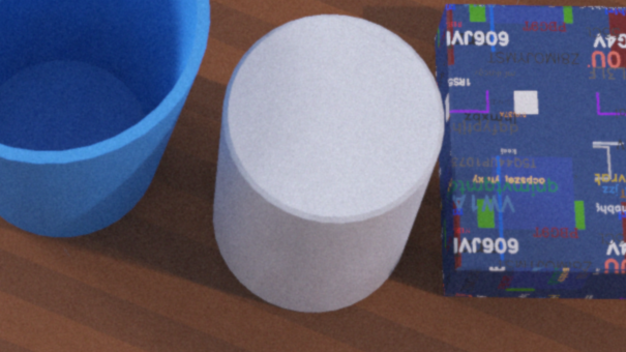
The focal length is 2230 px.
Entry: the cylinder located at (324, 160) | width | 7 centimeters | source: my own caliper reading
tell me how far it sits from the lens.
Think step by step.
Physical size = 7.0 cm, as given
Endpoints: (221, 126), (420, 199)
Size in pixels = √((420 - 221)² + (199 - 126)²) = 212 px
Depth = focal length · physical size / size in pixels = 2230 · 7.0 / 212 = 73.6 cm
